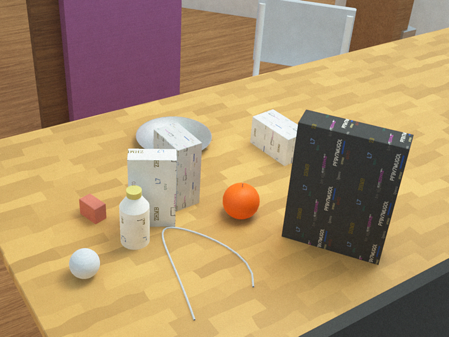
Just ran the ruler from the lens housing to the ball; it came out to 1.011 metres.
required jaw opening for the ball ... 0.049 metres
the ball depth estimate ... 1.011 metres
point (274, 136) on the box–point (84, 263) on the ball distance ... 0.525 metres
